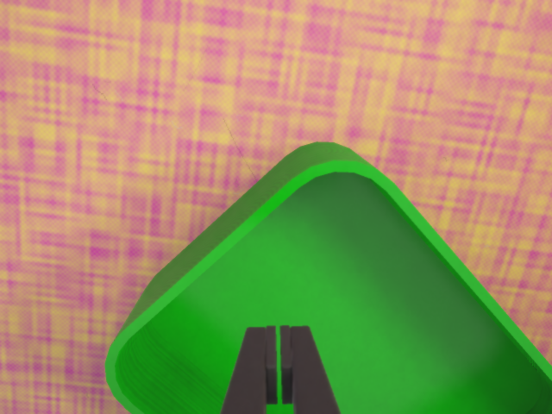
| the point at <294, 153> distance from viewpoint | 17.7 cm |
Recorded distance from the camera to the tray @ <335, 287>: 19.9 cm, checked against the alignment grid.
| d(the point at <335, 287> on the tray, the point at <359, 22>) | 11.9 cm |
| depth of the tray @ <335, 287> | 19.9 cm |
